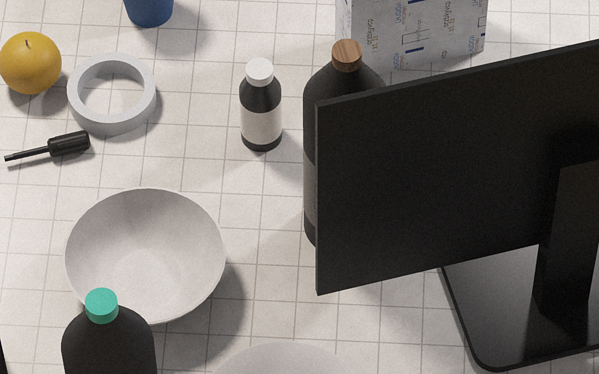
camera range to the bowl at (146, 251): 2.58 m
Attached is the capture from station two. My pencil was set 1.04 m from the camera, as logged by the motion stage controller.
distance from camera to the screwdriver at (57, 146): 2.64 m
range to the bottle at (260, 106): 2.58 m
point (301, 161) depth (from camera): 2.65 m
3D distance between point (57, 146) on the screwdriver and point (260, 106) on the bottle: 0.24 m
